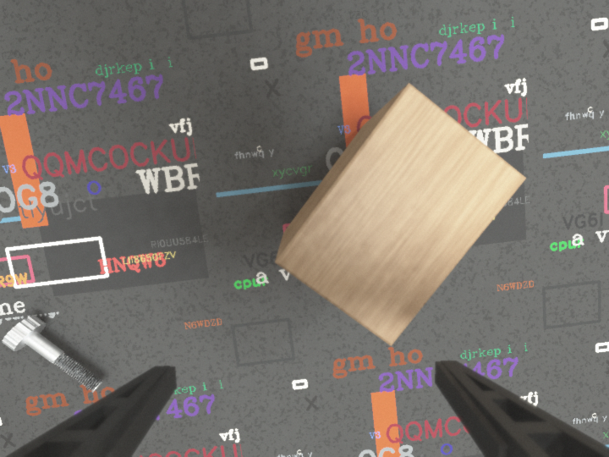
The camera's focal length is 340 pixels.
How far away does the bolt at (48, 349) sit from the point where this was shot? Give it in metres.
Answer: 0.197m
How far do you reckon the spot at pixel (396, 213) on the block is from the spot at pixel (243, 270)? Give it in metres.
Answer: 0.114m
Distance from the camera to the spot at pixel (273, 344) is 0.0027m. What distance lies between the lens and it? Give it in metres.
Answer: That 0.0027m doesn't fit this picture. I'd estimate 0.212m.
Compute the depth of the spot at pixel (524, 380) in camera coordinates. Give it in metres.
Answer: 0.218m
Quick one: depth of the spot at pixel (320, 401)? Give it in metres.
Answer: 0.217m
